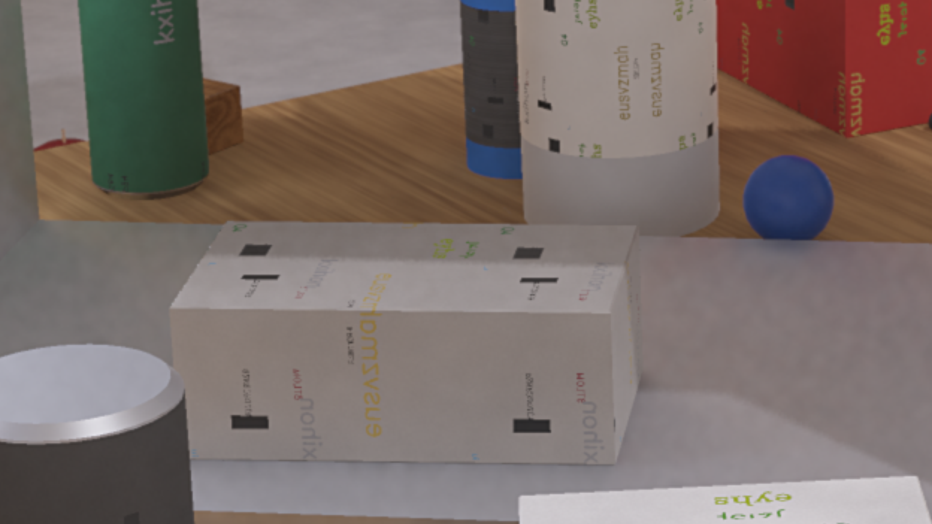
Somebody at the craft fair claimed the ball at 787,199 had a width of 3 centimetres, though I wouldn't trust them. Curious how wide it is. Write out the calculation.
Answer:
Distance from the camera ≈ 153.2 cm
Endpoints: (743, 197), (832, 197)
Size in pixels = 832 − 743 = 89 px
Focal length ≈ 3540 px
True size = distance from the camera × size in pixels / focal length = 153.2 × 89 / 3540 = 3.9 cm
